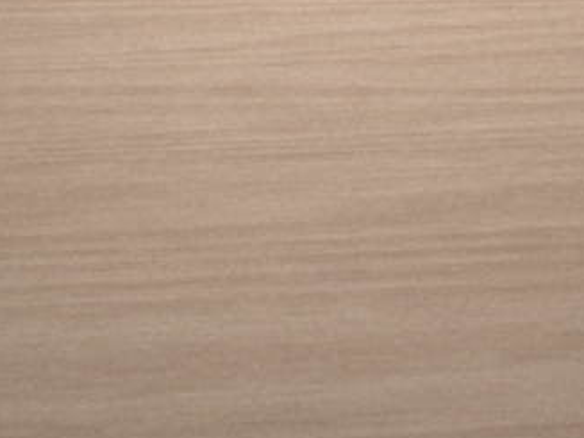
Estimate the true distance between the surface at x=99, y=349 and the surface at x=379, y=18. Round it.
around 25 cm

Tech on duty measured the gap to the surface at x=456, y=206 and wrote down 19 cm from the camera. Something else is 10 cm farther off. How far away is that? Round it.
29 cm

